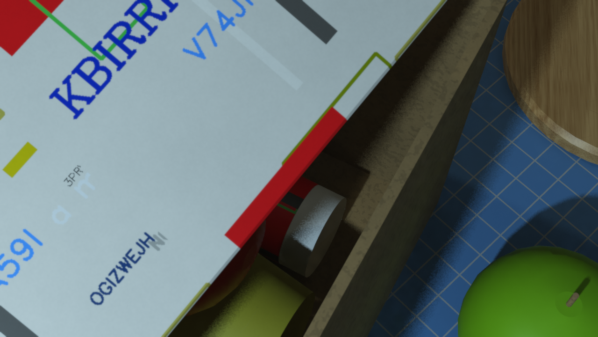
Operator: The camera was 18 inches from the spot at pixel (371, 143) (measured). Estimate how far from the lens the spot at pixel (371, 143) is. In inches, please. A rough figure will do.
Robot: 18
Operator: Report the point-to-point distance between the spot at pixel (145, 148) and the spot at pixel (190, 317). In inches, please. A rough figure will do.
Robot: 6
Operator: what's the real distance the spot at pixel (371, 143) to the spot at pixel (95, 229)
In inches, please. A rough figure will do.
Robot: 10
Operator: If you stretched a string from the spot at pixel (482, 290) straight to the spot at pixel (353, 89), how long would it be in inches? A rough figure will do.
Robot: 7
